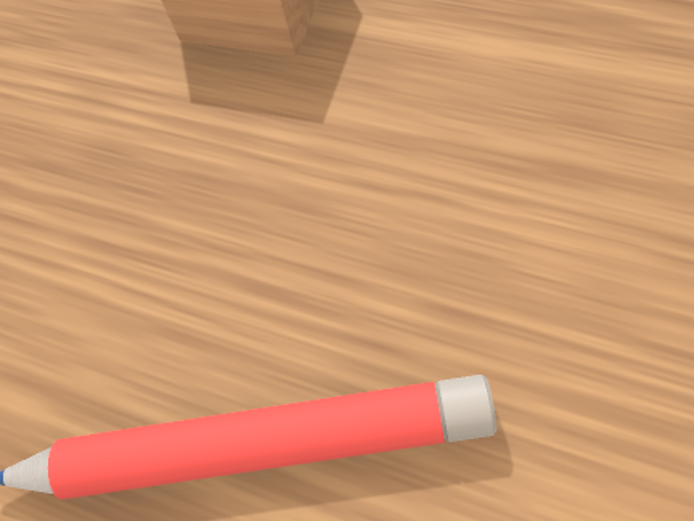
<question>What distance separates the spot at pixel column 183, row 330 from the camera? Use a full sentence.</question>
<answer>The spot at pixel column 183, row 330 sits 21.8 cm from the camera.</answer>
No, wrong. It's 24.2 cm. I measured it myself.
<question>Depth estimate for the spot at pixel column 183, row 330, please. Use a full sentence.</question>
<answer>Measured from the camera, the spot at pixel column 183, row 330 is 24.2 cm away.</answer>
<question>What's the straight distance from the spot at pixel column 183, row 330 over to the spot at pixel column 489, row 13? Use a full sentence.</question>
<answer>The 3D distance between the spot at pixel column 183, row 330 and the spot at pixel column 489, row 13 comes to 15.9 cm.</answer>
